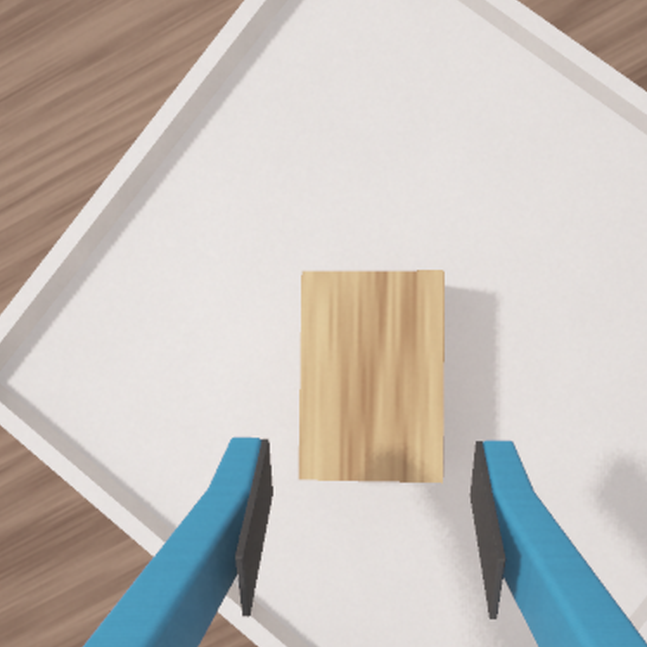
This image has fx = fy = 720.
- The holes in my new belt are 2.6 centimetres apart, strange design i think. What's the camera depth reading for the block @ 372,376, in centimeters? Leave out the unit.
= 22.8
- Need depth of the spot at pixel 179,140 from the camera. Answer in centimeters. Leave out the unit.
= 28.4
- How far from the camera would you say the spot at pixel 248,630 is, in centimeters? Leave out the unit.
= 24.9
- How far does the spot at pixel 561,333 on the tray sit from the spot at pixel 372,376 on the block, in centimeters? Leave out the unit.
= 7.5
